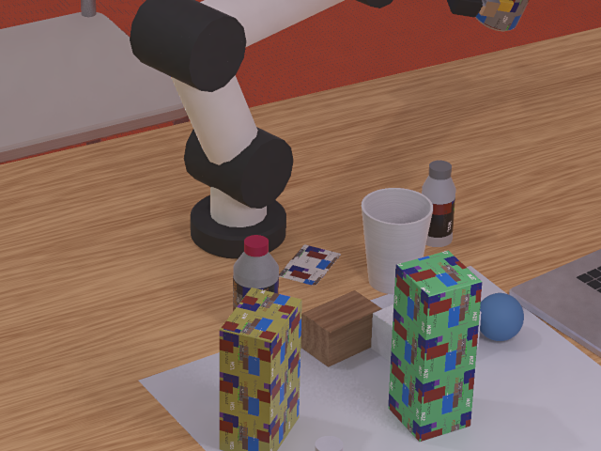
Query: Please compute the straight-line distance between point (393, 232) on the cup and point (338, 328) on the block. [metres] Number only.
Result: 0.17
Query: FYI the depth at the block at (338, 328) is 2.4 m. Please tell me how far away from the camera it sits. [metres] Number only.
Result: 2.4
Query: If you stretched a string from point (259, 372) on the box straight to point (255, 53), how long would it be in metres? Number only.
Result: 2.44
